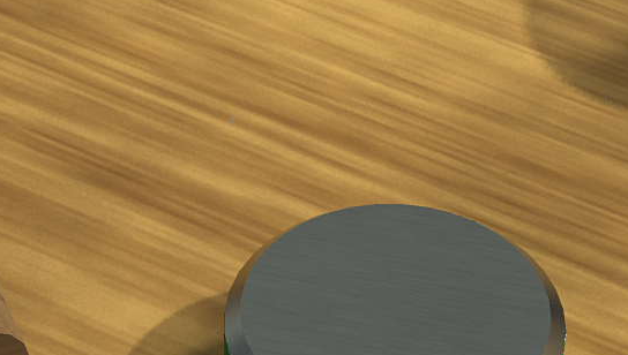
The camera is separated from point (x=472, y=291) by 70 centimeters.
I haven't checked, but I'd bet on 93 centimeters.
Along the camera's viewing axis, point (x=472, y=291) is 70 centimeters out.
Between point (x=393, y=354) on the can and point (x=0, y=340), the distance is 10 centimeters.
